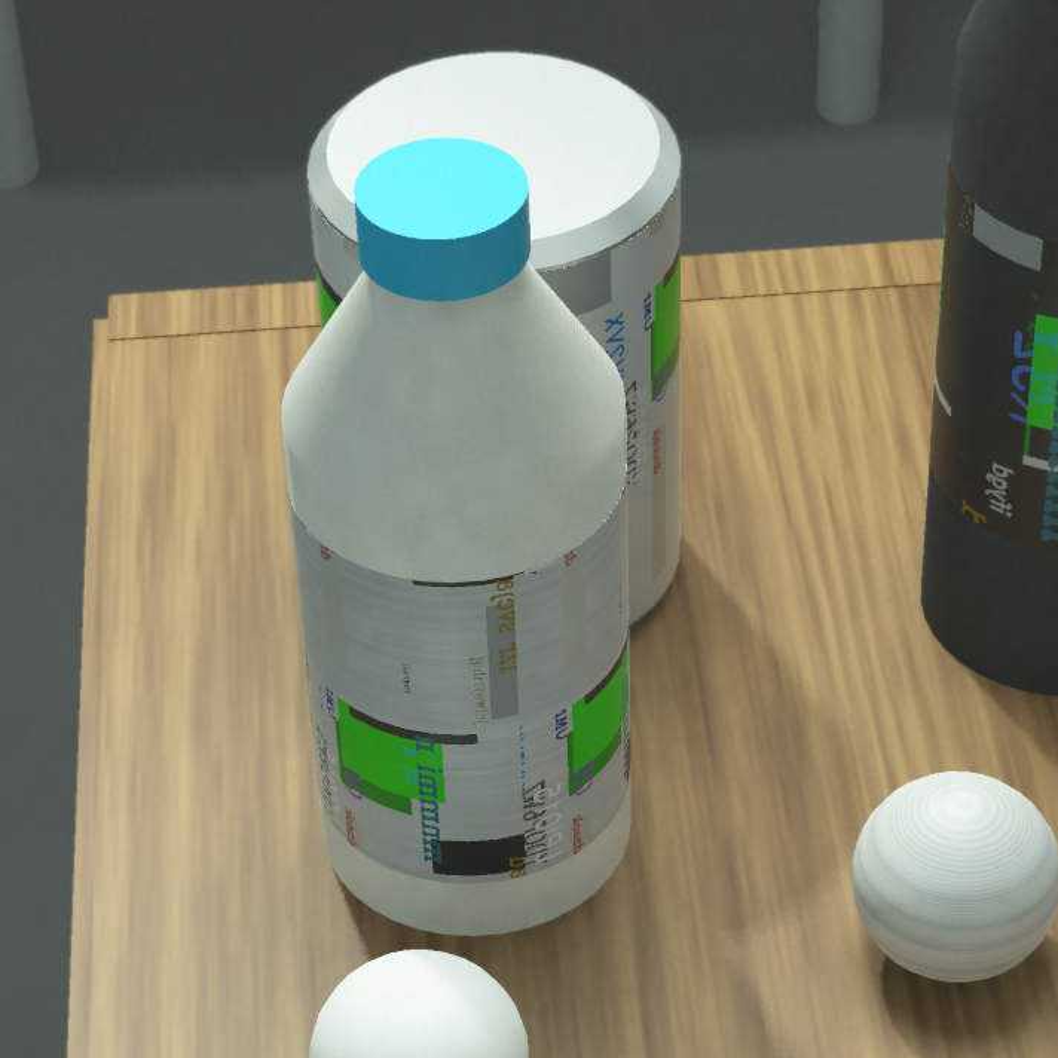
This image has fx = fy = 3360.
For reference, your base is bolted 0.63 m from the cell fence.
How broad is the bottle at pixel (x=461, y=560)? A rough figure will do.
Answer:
approx. 0.06 m
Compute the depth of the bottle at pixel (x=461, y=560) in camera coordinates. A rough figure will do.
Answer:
approx. 0.59 m
